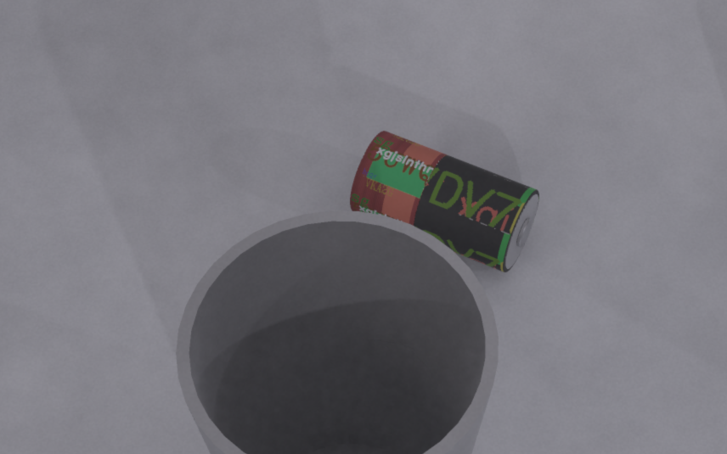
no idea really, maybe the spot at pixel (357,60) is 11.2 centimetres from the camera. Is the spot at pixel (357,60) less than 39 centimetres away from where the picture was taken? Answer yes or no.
no
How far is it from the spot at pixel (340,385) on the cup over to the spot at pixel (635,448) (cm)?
8.8 centimetres
